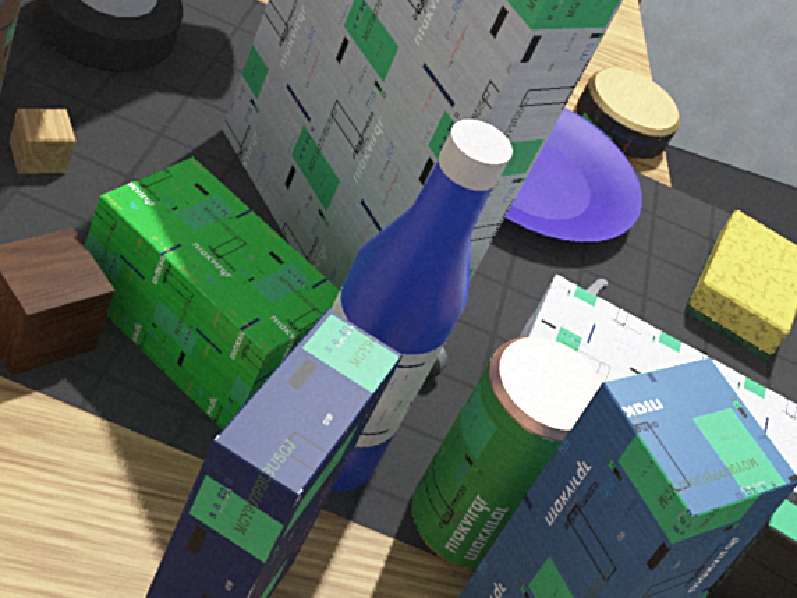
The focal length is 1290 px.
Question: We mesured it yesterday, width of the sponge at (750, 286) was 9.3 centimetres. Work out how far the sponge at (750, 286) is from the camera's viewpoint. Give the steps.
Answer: Actual size = 9.3 cm, as given
Endpoints: (707, 259), (794, 311)
Size in the image = sqrt((794 - 707)^2 + (311 - 259)^2) = 101 px
Distance from the camera = focal length * actual size / size in the image = 1290 * 9.3 / 101 = 118.8 cm
